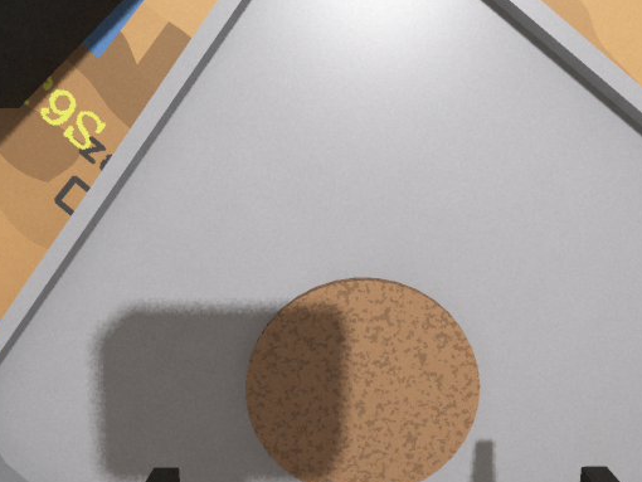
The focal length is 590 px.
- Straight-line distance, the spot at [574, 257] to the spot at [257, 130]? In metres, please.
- Roughly 0.12 m.
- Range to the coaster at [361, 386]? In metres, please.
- Roughly 0.217 m.
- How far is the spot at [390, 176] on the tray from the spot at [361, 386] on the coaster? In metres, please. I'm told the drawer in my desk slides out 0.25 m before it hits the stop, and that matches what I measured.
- Roughly 0.077 m.
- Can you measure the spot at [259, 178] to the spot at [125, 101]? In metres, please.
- Roughly 0.052 m.
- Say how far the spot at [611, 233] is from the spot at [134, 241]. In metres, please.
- Roughly 0.168 m.
